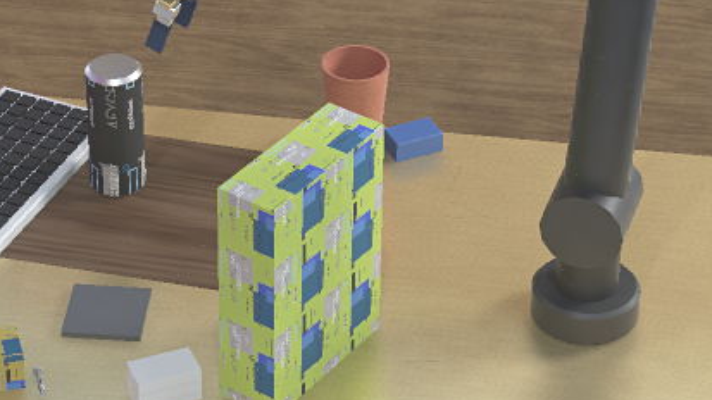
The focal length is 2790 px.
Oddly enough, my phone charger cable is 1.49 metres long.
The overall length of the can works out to 0.14 metres.
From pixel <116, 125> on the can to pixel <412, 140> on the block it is 0.3 metres.
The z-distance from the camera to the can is 2.61 metres.
